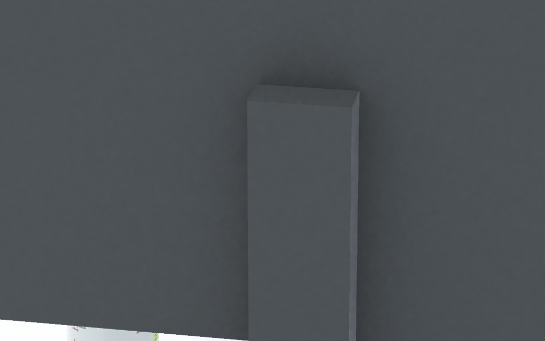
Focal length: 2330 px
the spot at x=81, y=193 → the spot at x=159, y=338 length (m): 0.32
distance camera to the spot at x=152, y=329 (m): 1.3
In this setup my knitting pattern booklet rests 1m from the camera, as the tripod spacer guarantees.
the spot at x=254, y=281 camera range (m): 1.25
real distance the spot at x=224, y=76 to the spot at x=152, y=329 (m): 0.16
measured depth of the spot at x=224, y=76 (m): 1.23
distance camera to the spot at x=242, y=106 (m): 1.24
